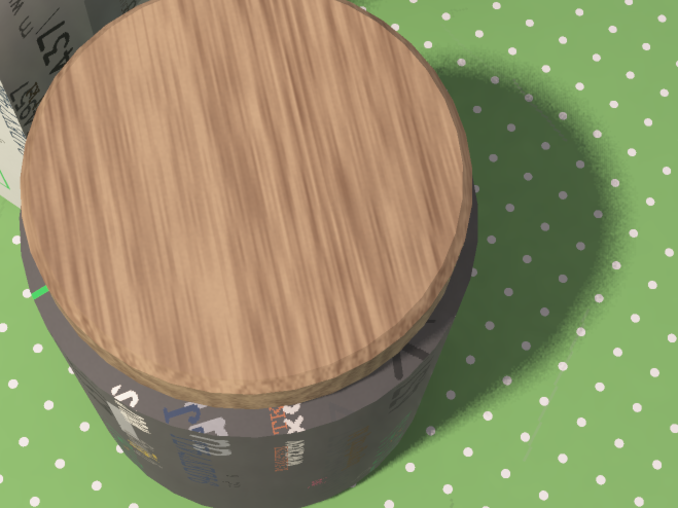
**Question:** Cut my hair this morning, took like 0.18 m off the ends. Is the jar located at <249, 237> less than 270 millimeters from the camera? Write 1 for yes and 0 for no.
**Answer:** 1

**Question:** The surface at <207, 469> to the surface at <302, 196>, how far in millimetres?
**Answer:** 71 millimeters

